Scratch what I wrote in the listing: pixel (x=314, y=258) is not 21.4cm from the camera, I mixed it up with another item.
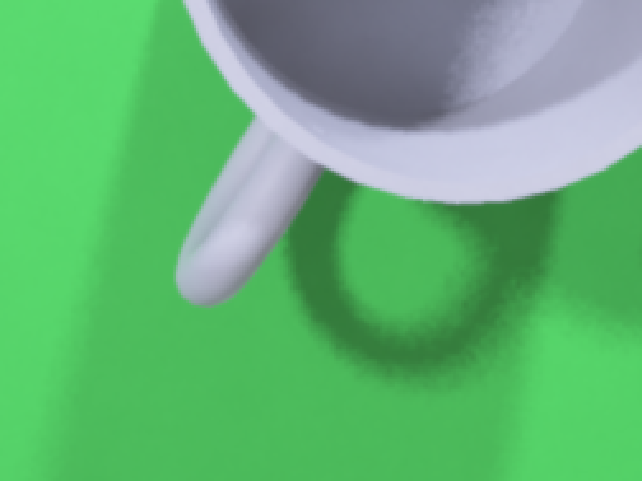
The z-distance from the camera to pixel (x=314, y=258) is 28.9cm.
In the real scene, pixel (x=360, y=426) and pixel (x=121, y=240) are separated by 6.7cm, point to point.
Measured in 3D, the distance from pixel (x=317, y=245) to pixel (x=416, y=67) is 4.4cm.
